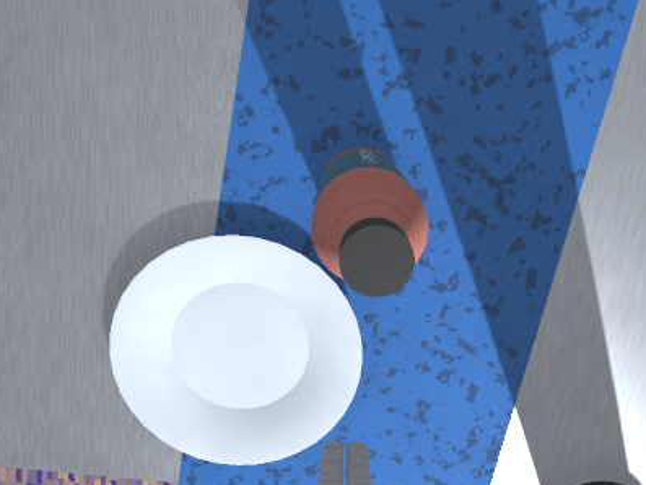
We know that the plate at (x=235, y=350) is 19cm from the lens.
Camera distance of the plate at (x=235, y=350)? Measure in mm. 190 mm
